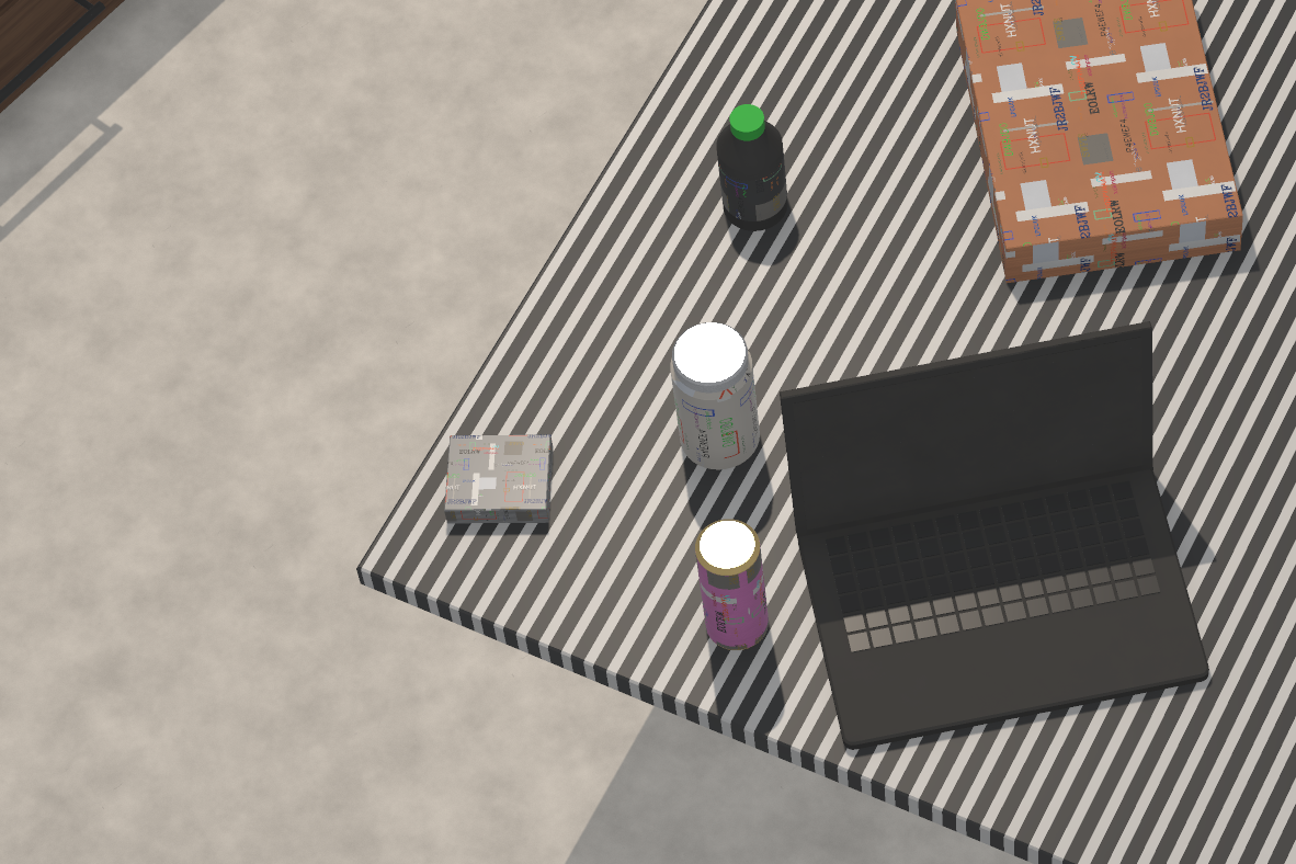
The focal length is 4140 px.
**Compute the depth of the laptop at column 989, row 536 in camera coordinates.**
3.49 meters

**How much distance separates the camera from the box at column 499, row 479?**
3.53 meters

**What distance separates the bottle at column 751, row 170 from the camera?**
3.61 meters

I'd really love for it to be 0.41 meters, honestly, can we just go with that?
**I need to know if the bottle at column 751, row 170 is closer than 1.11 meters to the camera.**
No

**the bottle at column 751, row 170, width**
0.06 meters

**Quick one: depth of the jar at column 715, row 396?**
3.45 meters

